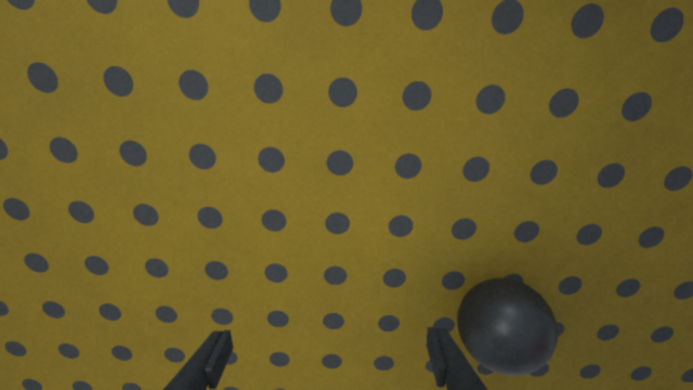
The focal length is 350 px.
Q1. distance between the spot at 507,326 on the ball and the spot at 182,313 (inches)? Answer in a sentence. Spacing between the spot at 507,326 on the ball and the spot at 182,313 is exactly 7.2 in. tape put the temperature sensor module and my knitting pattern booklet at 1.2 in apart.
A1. Measured in 3D, the distance from the spot at 507,326 on the ball to the spot at 182,313 is 7.2 in.

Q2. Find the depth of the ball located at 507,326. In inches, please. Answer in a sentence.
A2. The range from the camera to the ball located at 507,326 is 6.5 in.

